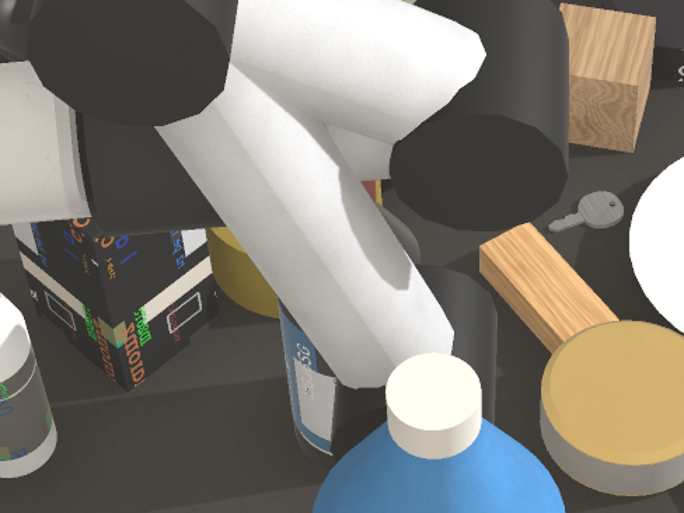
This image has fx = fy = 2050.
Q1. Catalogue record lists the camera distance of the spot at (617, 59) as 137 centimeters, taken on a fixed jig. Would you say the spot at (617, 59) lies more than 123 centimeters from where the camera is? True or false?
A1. true

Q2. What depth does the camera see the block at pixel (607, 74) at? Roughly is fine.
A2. Depth: 136 centimeters.

